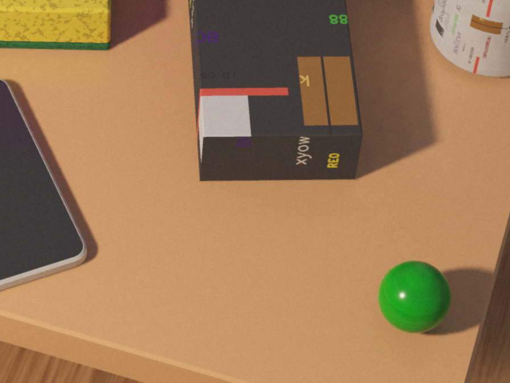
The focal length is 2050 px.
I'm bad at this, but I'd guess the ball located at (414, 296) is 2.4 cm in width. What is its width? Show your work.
Depth ~ 111.6 cm
Endpoints: (378, 296), (450, 296)
Apparent size = 450 - 378 = 72 px
Real size = depth * apparent size / focal length = 111.6 * 72 / 2050 = 3.9 cm
